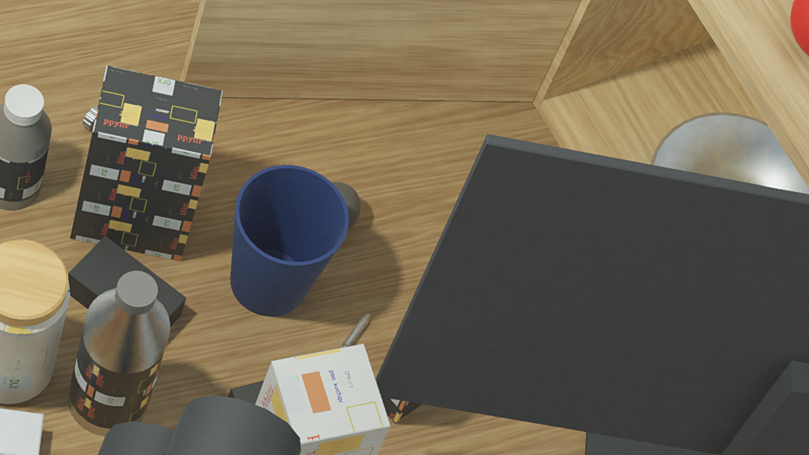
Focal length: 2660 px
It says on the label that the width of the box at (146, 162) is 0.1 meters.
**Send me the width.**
0.1 meters.

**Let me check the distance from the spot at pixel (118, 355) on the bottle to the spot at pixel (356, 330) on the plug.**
0.29 meters.

